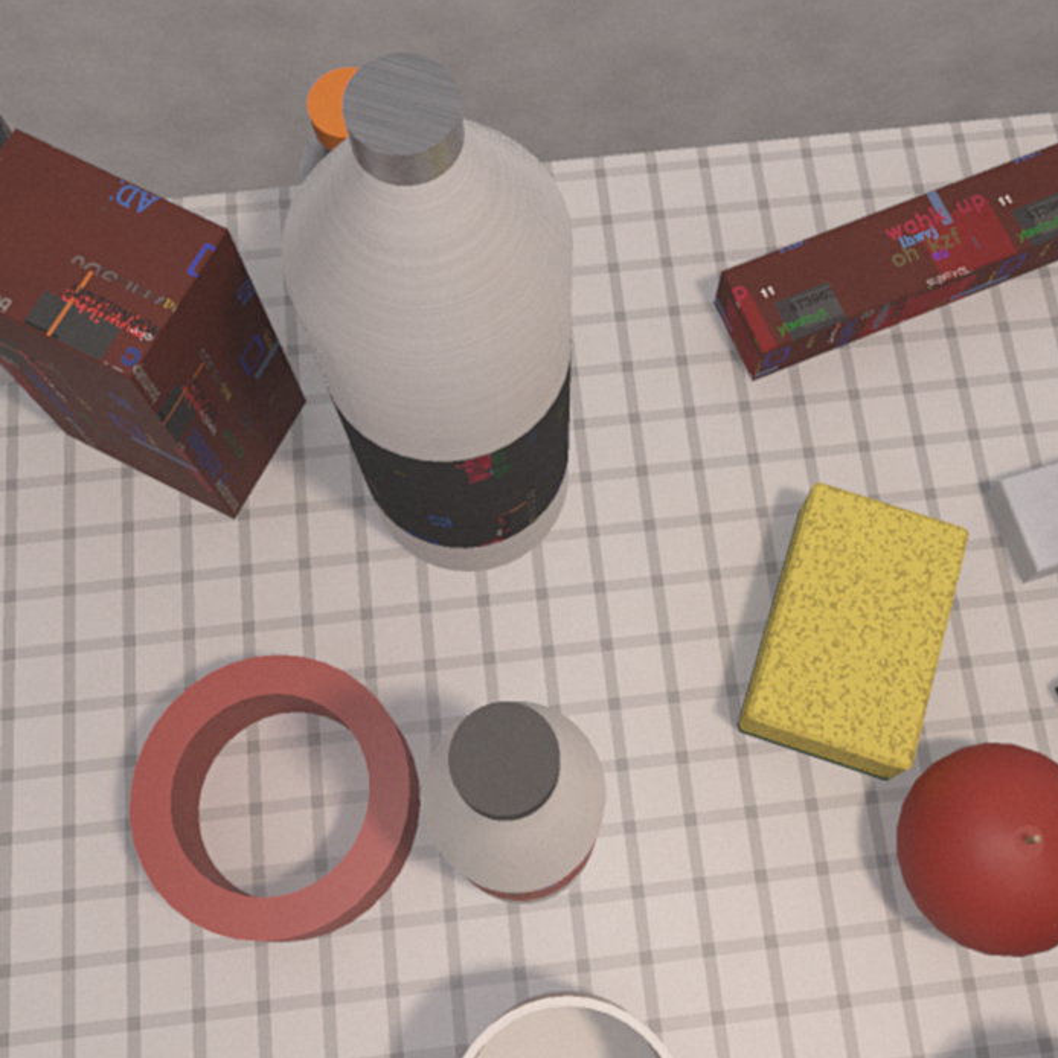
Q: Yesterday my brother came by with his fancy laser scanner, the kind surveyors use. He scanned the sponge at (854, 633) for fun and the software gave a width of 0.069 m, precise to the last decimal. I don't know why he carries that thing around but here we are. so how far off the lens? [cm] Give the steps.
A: Actual span ≈ 6.9 cm (given)
Edges: (772, 608), (937, 656)
Span in pixels = √((937 - 772)² + (656 - 608)²) = 172 px
Focal length ≈ 1480 px
Distance from the camera = focal length × actual span / span in pixels = 1480 × 6.9 / 172 = 59.4 cm
